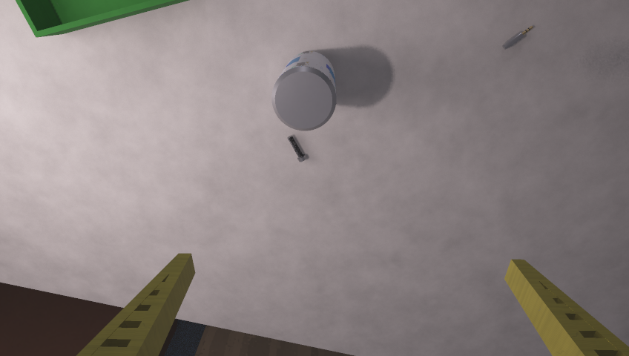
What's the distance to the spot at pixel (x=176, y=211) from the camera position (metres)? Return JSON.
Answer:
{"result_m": 0.558}
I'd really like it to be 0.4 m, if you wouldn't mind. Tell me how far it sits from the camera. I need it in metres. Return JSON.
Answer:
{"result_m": 0.558}
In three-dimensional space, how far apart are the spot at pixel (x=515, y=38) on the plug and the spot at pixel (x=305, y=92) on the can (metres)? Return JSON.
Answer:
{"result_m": 0.275}
